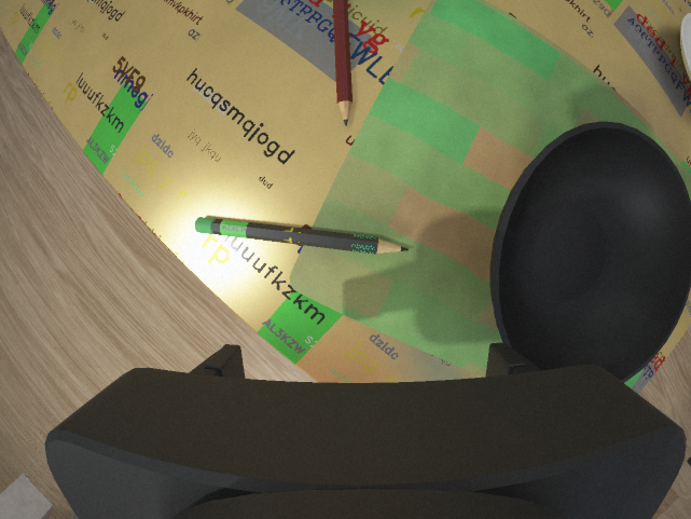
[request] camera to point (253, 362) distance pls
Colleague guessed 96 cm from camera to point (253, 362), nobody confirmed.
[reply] 95.5 cm
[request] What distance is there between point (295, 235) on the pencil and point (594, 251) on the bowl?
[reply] 17.4 cm
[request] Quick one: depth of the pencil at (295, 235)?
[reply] 17.2 cm
